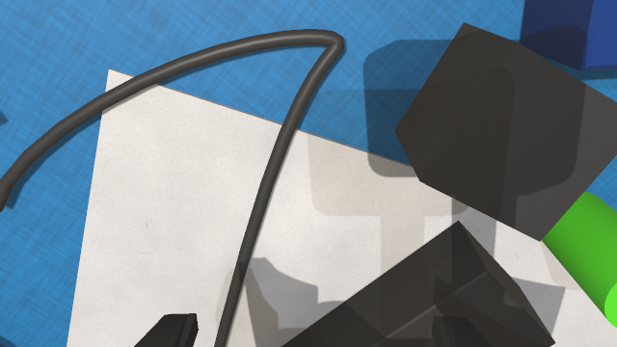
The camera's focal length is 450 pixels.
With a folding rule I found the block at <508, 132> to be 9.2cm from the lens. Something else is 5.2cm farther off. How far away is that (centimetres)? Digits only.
14.4

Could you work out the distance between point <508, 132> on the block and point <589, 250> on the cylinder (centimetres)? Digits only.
4.6

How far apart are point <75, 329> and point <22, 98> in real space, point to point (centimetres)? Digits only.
8.2

